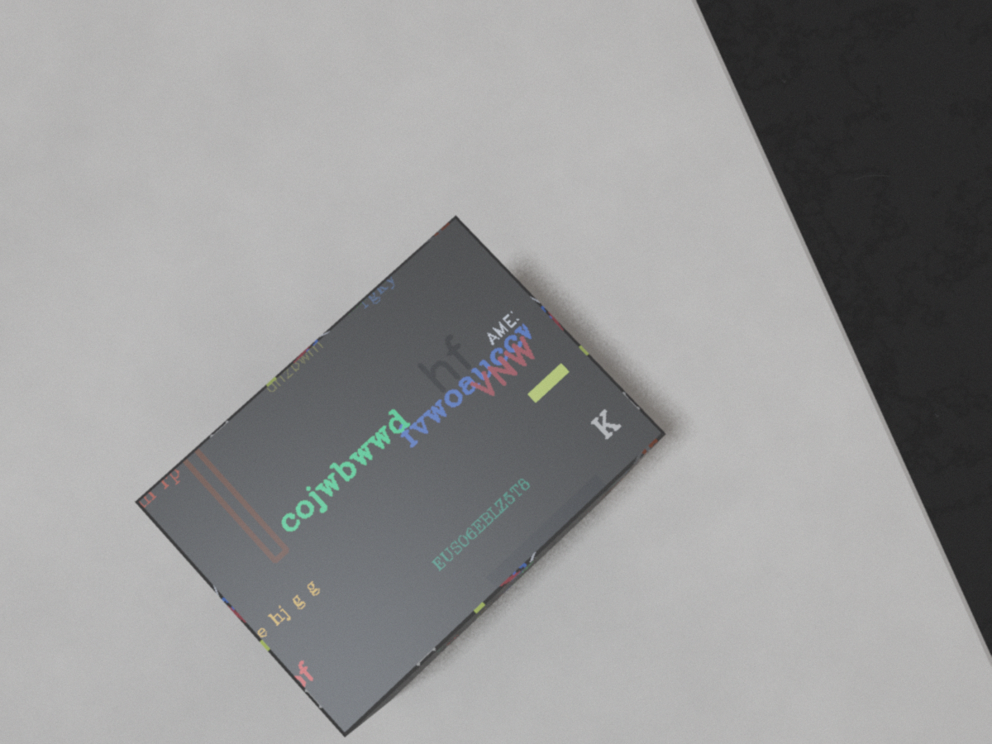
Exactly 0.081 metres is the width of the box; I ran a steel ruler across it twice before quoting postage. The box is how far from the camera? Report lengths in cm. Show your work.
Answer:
Actual span ≈ 8.1 cm (from the question)
Edges: (241, 620), (566, 330)
Span in the image = √((566 - 241)² + (620 - 330)²) = 436 px
Focal length ≈ 1430 px
Distance from the camera = focal length × actual span / span in the image = 1430 × 8.1 / 436 = 26.6 cm
